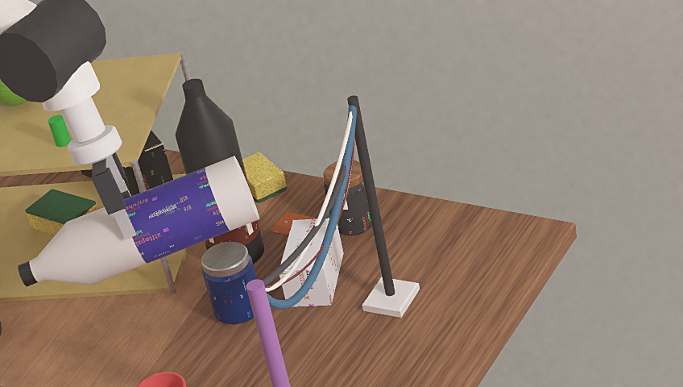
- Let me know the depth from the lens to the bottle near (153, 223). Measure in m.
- about 1.83 metres
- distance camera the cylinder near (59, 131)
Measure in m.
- about 2.15 metres
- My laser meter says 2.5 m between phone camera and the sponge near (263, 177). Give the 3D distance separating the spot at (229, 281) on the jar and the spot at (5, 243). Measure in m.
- about 0.54 metres
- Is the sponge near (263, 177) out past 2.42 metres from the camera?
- yes
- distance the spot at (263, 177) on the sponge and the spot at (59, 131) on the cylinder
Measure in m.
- about 0.4 metres
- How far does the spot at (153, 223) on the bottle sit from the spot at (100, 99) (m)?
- about 0.52 metres
